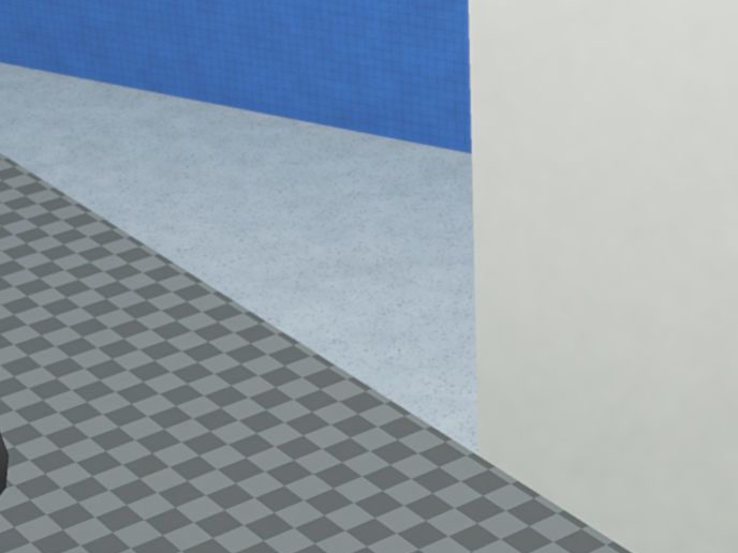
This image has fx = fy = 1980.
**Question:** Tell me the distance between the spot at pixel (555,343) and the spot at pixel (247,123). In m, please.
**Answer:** 2.56 m

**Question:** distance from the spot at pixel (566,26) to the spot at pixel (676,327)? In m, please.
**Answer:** 0.26 m

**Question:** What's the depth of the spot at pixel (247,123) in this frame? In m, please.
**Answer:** 4.08 m

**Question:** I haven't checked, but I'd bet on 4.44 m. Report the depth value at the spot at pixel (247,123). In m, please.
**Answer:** 4.08 m

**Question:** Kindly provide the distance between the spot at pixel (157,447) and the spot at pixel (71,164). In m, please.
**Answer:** 2.73 m

